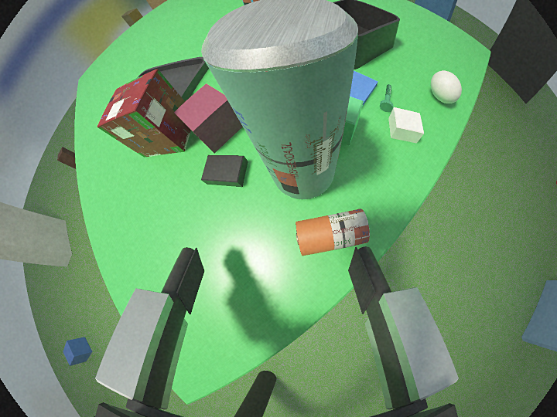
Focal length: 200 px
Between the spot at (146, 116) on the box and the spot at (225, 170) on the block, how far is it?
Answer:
~8.8 centimetres
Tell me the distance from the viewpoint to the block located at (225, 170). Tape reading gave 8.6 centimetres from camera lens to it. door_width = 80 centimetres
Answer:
The camera is 8.6 centimetres from the block located at (225, 170).
